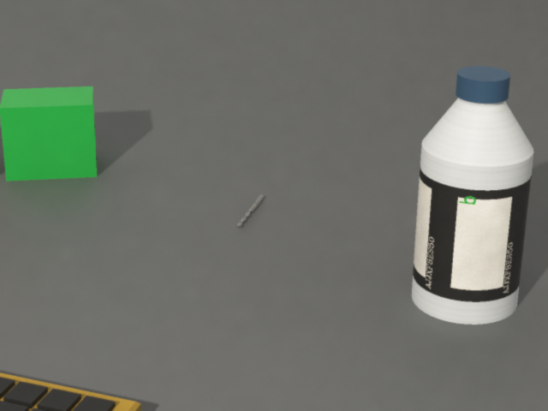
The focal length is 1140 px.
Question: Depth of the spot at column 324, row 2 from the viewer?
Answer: 142.3 centimetres.

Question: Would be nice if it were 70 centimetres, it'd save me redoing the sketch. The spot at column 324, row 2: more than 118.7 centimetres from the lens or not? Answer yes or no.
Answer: Yes.

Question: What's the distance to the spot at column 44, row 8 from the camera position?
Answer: 137.8 centimetres.

